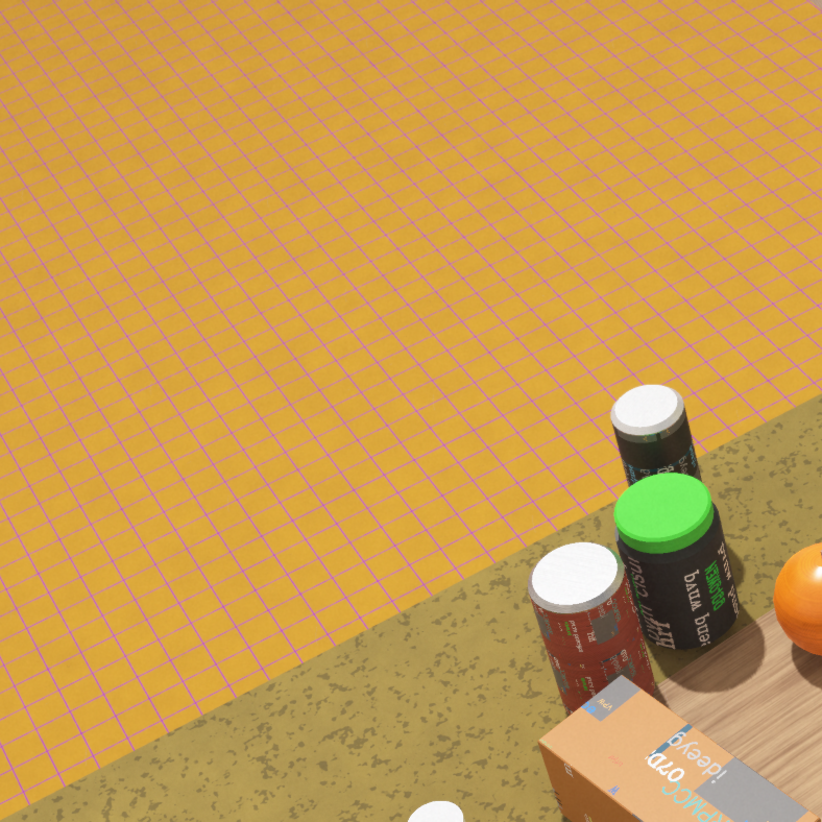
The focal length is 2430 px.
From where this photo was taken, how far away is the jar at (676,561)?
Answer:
1.66 m.
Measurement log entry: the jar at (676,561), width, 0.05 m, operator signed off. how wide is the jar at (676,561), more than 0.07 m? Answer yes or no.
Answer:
No.
